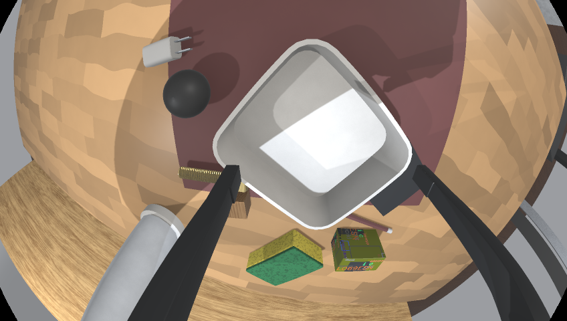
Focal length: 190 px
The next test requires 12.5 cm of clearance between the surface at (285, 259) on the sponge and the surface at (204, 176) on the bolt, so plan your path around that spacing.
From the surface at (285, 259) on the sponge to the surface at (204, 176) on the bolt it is 16.1 cm.
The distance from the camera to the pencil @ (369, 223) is 25.5 cm.
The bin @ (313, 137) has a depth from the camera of 20.4 cm.
